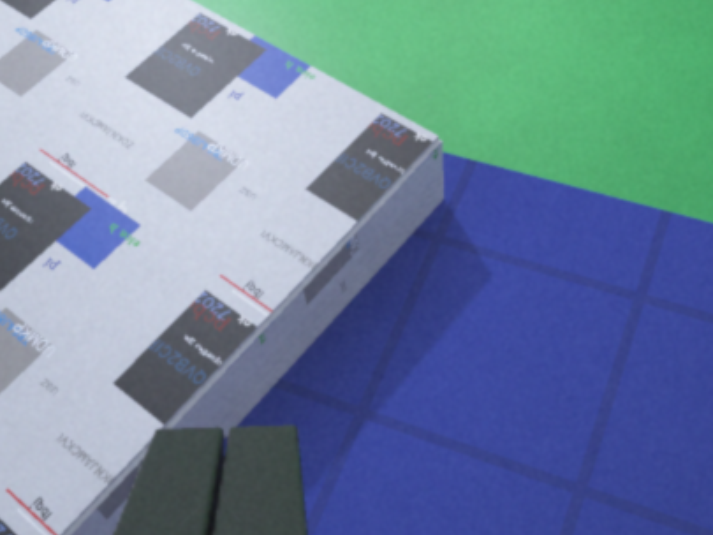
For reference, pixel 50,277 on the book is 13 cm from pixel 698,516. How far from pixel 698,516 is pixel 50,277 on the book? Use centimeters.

13 cm

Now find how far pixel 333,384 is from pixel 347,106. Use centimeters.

5.9 cm

